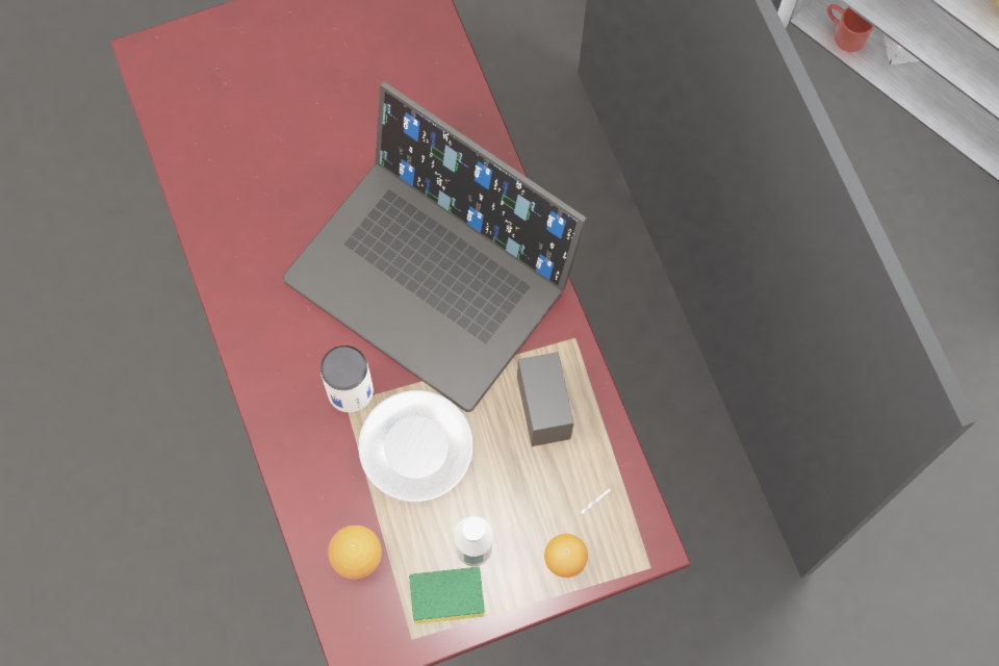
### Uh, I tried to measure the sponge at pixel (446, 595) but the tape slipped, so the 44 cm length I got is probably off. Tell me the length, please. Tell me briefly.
Maybe 10 cm.

